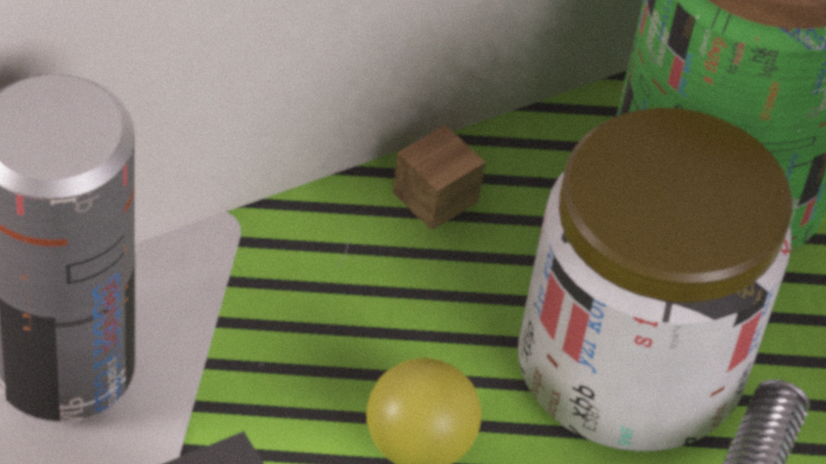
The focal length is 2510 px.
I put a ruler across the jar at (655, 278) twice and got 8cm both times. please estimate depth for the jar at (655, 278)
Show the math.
Physical size = 8.0 cm (your figure)
Edge pixels: (540, 240), (768, 316)
Size in pixels = √((768 - 540)² + (316 - 240)²) = 240 px
Depth = focal length × physical size / size in pixels = 2510 × 8.0 / 240 = 83.7 cm
